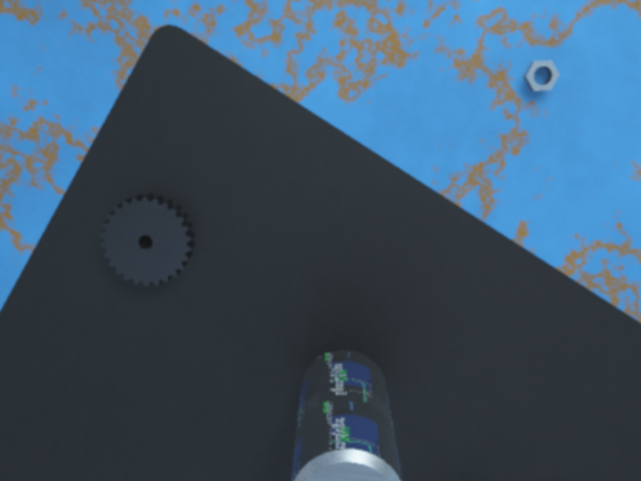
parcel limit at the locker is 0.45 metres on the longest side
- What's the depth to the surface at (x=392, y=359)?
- 0.46 metres
